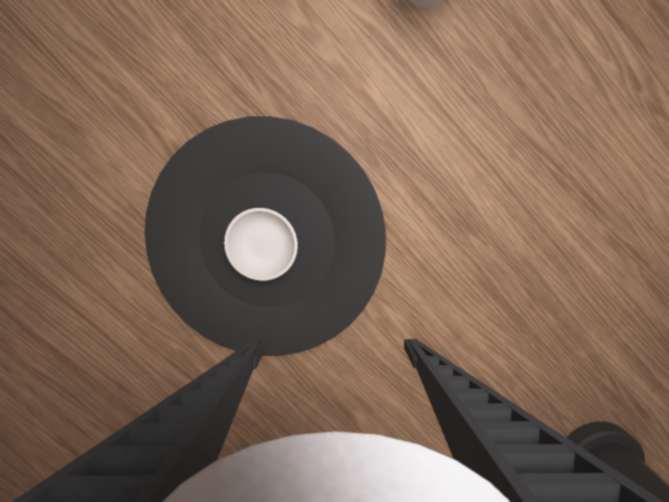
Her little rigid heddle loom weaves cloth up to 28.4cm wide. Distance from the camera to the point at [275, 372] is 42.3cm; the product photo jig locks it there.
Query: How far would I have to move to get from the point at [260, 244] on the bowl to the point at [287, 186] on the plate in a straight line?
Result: Straight line: 7cm.
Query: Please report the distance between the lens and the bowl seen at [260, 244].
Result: 38.6cm from the camera.
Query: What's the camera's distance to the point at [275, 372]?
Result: 42.3cm.
